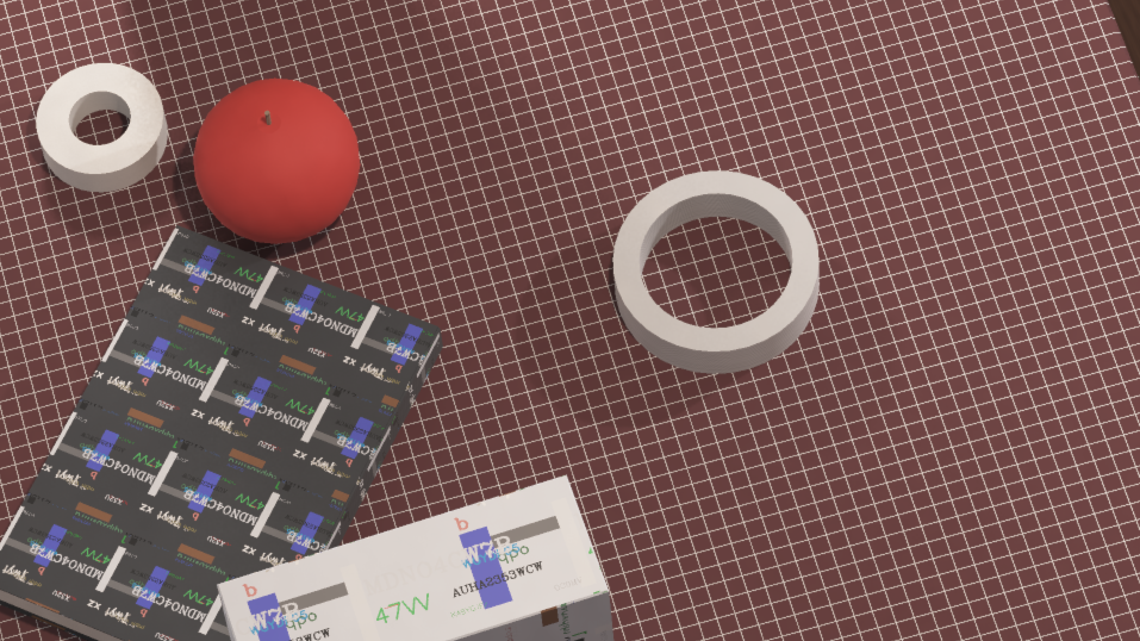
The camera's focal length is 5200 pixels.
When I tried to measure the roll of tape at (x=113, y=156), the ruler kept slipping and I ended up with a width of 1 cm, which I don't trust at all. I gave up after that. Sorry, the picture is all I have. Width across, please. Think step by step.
Distance from the camera ≈ 264.5 cm
Endpoints: (41, 142), (163, 112)
Span in pixels = sqrt((163 - 41)^2 + (142 - 112)^2) = 126 px
Real span = distance from the camera * span in pixels / focal length = 264.5 * 126 / 5200 = 6.4 cm
